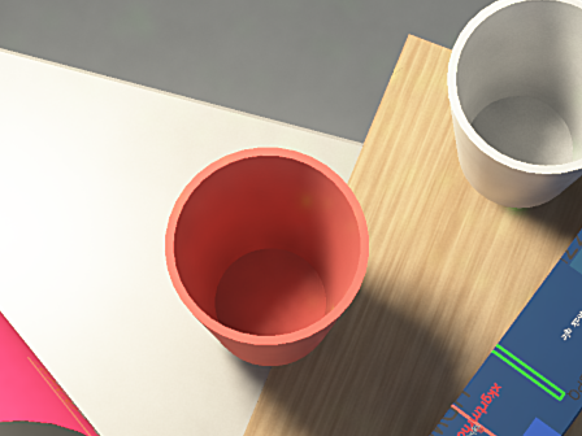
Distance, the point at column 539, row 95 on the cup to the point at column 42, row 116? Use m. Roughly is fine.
0.2 m.

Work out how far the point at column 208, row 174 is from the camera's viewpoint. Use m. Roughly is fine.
0.66 m.

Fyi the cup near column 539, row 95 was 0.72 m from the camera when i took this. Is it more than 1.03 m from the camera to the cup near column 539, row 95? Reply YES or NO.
NO.

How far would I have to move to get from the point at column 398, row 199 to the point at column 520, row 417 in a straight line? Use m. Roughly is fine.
0.13 m.

